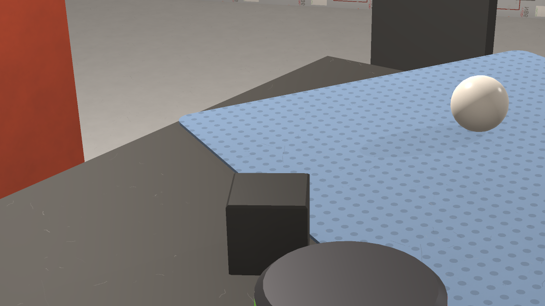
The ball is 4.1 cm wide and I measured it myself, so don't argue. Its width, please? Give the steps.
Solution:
Real size ≈ 4.1 cm, as given
So the width is 4.1 cm.
